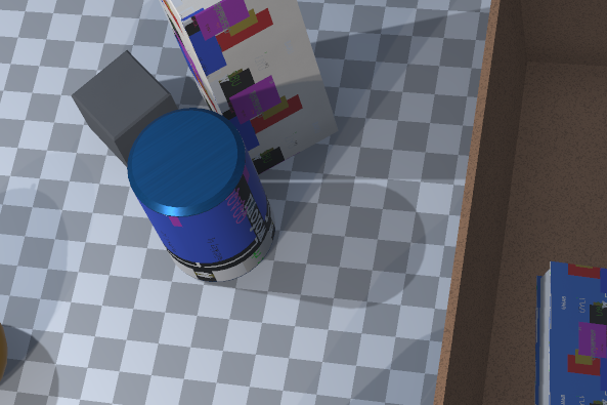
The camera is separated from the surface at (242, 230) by 1.12 meters.
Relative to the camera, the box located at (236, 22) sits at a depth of 1.05 meters.
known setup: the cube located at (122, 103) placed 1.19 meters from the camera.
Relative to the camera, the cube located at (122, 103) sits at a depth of 1.19 meters.
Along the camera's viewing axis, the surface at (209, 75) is 1.08 meters out.
